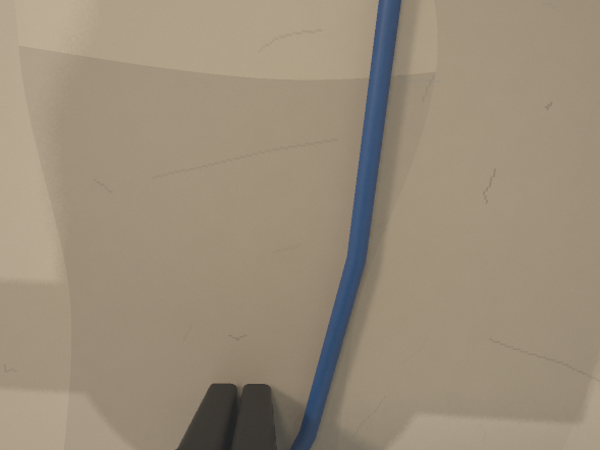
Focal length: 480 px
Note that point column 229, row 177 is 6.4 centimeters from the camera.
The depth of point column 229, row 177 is 6.4 centimeters.
